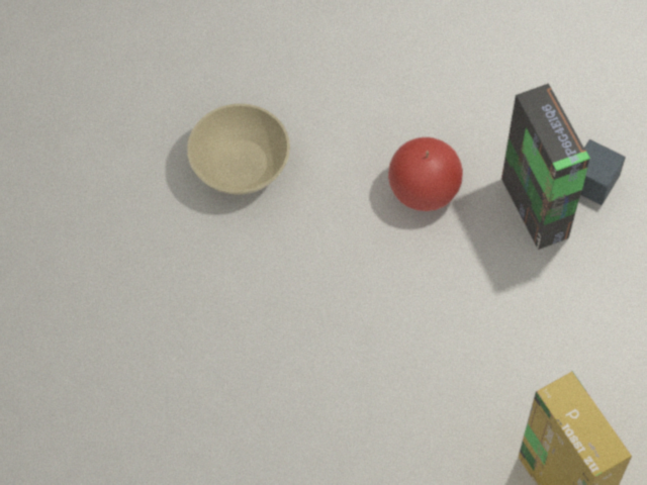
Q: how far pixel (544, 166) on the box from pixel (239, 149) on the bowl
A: Roughly 0.4 m
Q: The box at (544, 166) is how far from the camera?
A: Roughly 1.7 m
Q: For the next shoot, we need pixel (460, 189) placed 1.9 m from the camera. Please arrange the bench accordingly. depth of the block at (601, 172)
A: Roughly 1.8 m
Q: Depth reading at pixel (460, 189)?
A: Roughly 1.8 m
